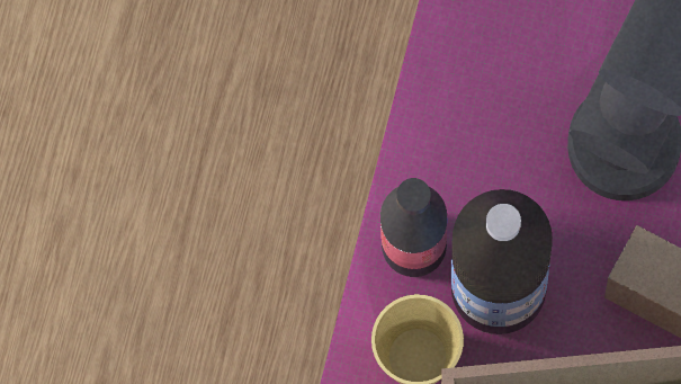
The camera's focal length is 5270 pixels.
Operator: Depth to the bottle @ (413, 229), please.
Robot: 4.7 meters
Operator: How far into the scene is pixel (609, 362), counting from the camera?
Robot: 4.62 meters
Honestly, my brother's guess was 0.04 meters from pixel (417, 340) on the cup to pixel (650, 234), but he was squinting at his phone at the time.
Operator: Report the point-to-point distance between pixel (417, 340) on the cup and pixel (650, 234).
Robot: 0.24 meters
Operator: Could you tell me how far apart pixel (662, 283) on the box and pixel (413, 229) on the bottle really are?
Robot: 0.24 meters
